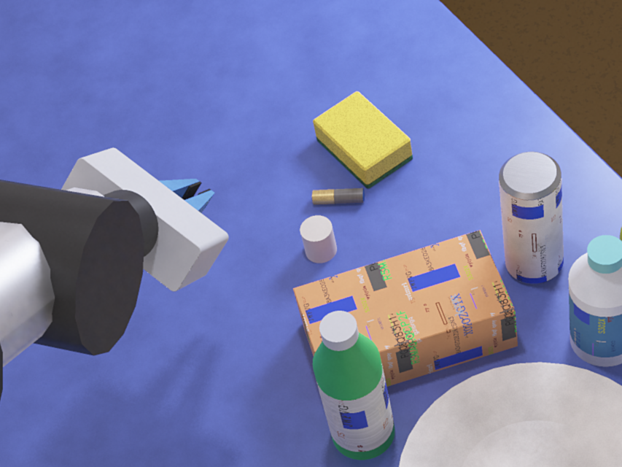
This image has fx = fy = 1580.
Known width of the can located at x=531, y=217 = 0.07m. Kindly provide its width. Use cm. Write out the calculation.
True span = 7.0 cm (your figure)
No estimate is needed, so the answer is 7.0 cm.
